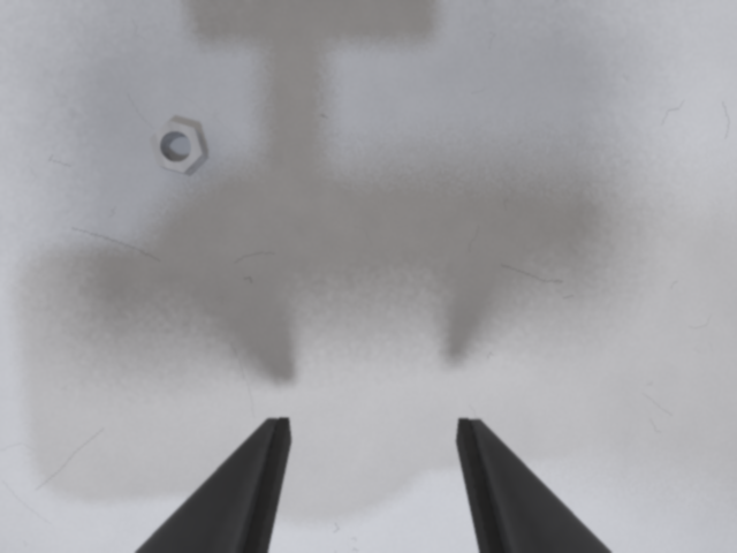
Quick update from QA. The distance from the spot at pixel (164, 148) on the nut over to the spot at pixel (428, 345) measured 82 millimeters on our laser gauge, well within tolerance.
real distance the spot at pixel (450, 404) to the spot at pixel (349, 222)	56 millimeters
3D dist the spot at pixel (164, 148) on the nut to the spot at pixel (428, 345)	82 millimeters
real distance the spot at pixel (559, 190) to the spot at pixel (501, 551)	86 millimeters
